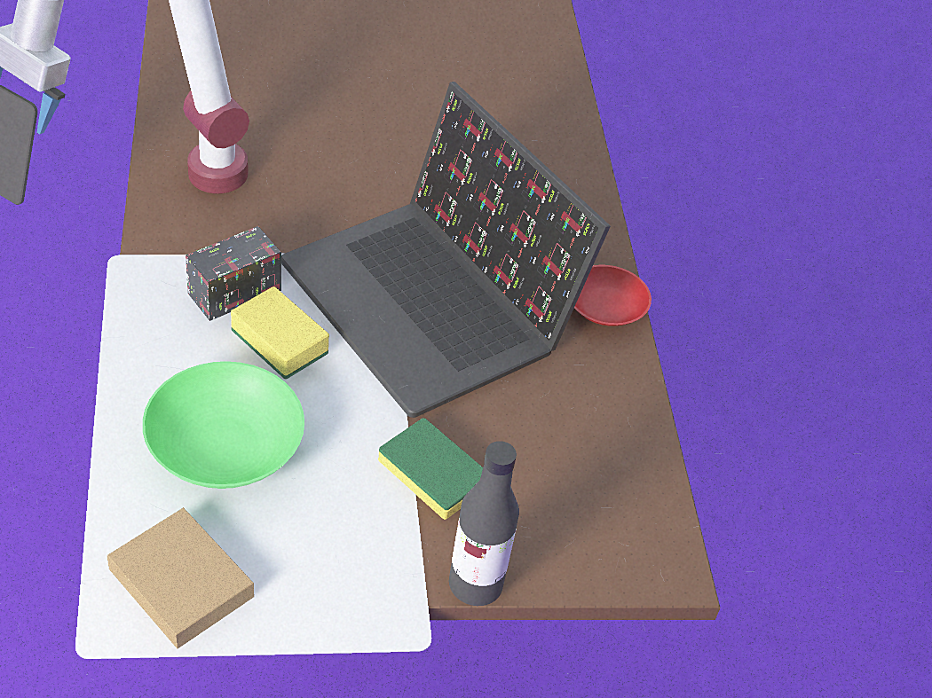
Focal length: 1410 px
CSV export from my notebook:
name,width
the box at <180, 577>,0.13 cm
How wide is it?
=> Roughly 0.13 m. The 0.13 cm figure must have the wrong number or unit.
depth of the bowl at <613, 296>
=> ~1.86 m
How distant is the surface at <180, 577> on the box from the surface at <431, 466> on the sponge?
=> ~0.32 m
